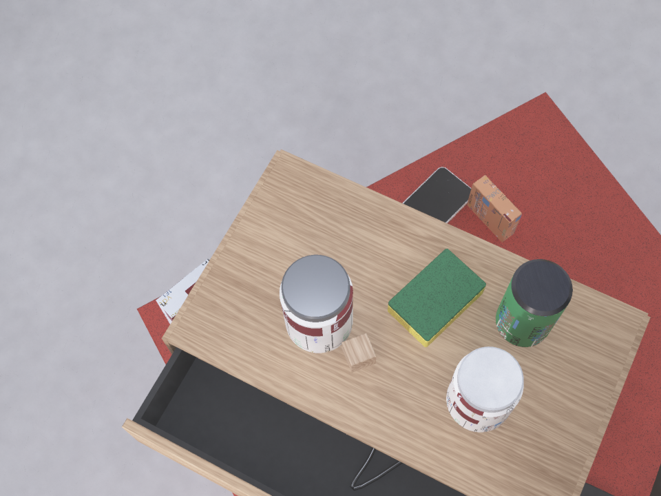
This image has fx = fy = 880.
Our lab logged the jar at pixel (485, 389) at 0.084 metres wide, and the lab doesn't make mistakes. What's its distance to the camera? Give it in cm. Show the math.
Physical size ≈ 8.4 cm (as stated)
Edges: (453, 376), (517, 403)
Size in the image = √((517 - 453)² + (403 - 376)²) = 69 px
Distance = focal length × physical size / size in the image = 880 × 8.4 / 69 = 107.1 cm
